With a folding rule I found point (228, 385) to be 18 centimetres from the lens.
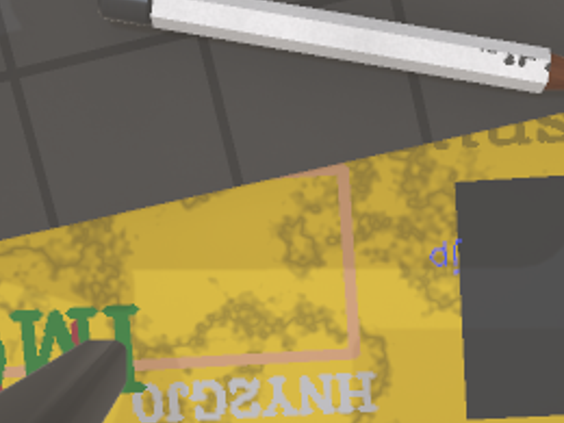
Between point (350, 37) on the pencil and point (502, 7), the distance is 3 centimetres.
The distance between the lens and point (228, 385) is 18 centimetres.
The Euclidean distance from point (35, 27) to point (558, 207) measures 10 centimetres.
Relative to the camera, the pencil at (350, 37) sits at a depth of 16 centimetres.
